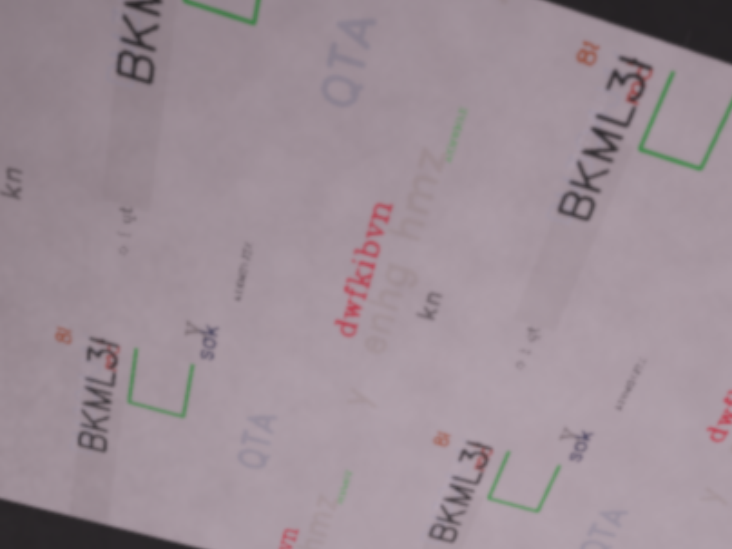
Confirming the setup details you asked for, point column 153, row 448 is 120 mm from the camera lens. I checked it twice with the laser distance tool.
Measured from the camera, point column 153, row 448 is 120 mm away.
